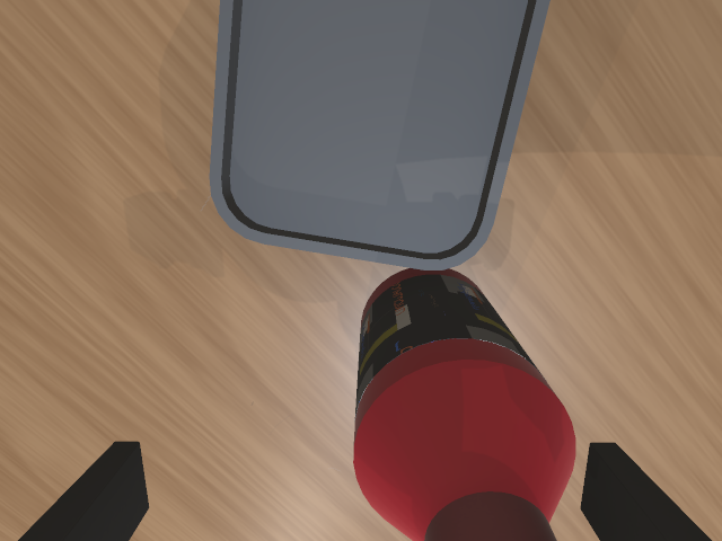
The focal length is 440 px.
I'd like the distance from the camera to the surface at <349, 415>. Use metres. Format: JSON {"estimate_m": 0.238}
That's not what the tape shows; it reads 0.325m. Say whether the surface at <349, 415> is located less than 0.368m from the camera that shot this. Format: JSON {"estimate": true}
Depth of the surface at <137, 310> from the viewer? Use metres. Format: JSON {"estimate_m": 0.305}
